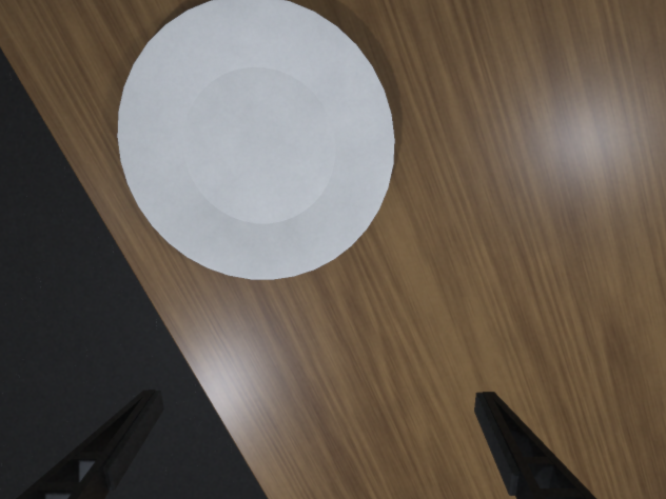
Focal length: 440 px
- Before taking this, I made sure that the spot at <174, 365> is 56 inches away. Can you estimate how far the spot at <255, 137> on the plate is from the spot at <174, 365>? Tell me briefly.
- 48 inches
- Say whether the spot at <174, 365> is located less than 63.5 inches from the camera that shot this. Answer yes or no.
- Yes.
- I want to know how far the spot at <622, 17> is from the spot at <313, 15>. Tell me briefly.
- I get 10.3 inches.
